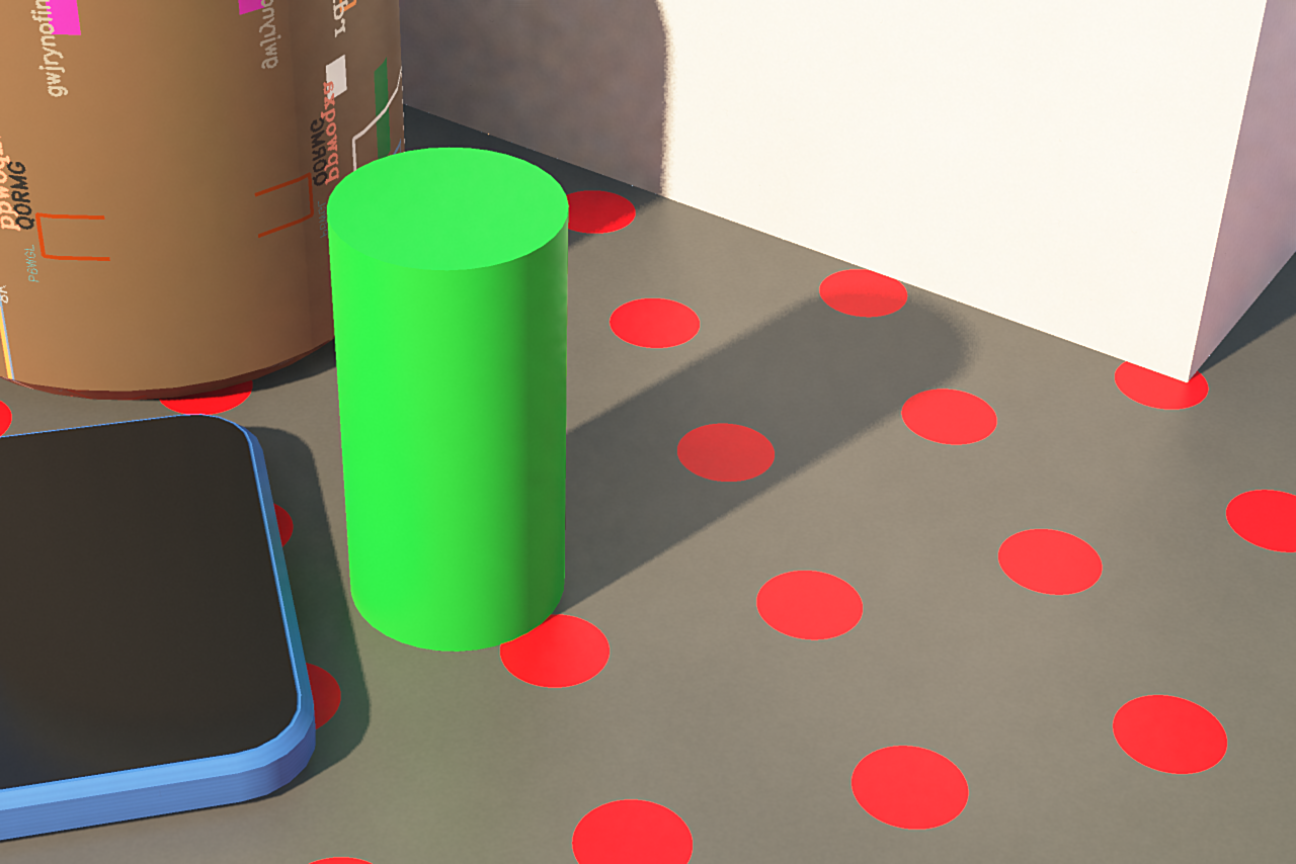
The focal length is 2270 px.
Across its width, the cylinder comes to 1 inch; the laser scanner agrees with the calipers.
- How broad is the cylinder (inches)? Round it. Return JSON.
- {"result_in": 1}
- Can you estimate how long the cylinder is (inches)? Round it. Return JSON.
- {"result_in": 2}
